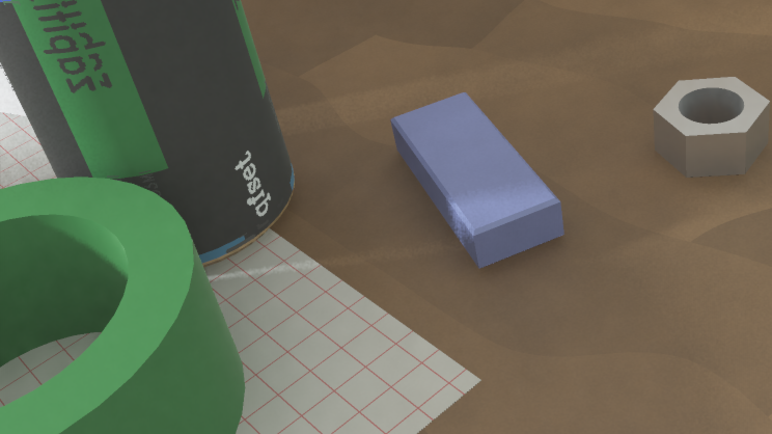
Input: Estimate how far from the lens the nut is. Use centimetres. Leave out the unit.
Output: 32.4
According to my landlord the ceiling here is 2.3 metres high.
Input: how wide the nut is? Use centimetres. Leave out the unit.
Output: 3.6
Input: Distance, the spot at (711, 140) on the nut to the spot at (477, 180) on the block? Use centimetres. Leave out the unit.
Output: 7.5
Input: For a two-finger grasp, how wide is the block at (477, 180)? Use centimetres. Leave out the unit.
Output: 3.1
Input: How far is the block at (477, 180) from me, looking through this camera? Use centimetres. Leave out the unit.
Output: 32.5
